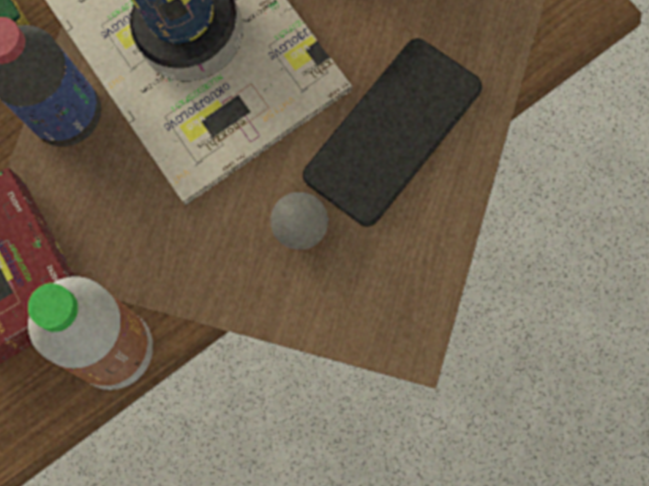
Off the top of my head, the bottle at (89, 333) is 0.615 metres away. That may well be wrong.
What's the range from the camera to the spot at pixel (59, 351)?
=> 0.966 metres
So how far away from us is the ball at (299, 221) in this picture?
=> 1.039 metres
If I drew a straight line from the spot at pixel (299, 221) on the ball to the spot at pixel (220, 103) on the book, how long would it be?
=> 0.132 metres
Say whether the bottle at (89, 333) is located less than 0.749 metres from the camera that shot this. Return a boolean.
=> false
